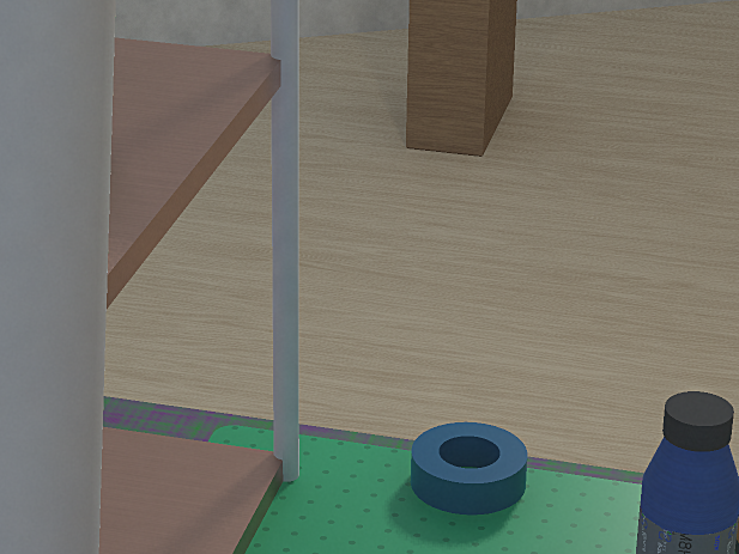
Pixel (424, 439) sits 108 centimeters from the camera.
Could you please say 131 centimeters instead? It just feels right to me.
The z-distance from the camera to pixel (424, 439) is 108 centimeters.
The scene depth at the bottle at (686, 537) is 91 centimeters.
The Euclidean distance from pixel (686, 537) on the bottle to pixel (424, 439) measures 21 centimeters.
